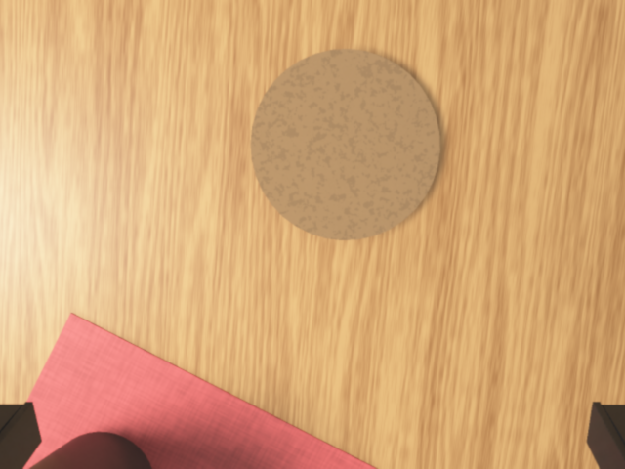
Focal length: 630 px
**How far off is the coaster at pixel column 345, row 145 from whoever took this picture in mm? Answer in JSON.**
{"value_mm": 324}

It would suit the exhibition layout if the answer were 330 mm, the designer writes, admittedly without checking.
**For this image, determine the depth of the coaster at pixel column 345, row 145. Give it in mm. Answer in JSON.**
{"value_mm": 324}

